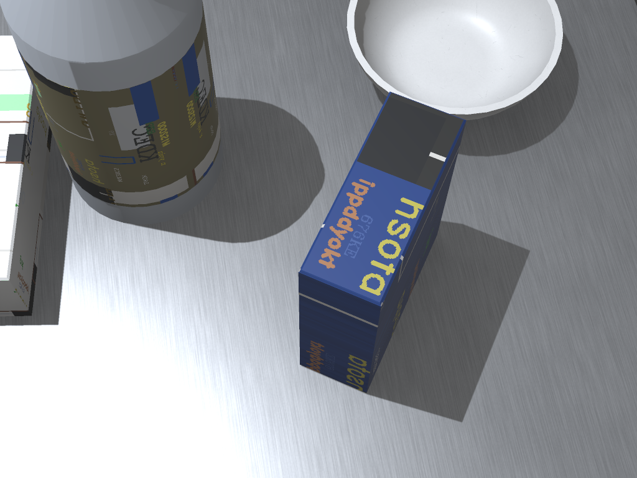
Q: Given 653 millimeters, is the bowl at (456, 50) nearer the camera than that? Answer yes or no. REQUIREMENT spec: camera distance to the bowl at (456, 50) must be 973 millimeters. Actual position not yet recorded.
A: yes
